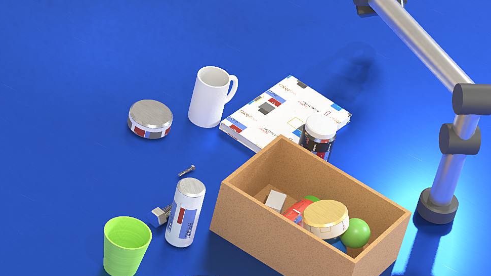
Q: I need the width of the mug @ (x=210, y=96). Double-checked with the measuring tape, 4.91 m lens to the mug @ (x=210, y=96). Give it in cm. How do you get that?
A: Distance = 491.0 cm (as stated)
Endpoints: (192, 93), (228, 101)
Size in the image = √((228 - 192)² + (101 - 93)²) = 37 px
Focal length ≈ 2620 px
Actual size = distance × size in the image / focal length = 491.0 × 37 / 2620 = 6.9 cm
